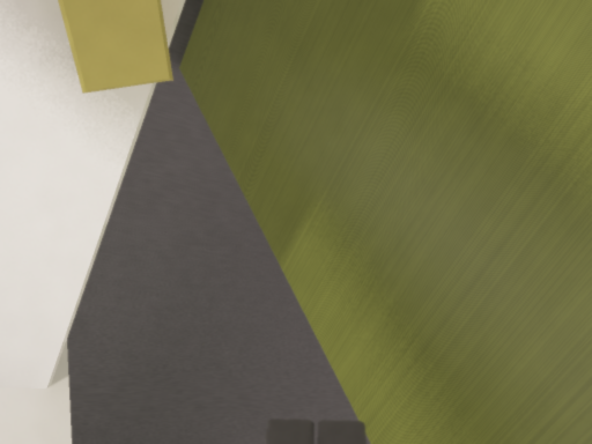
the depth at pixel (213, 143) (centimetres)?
about 110.9 cm

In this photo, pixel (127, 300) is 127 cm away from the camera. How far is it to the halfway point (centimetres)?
63.5 cm

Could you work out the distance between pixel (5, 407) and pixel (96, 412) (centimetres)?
about 130 cm

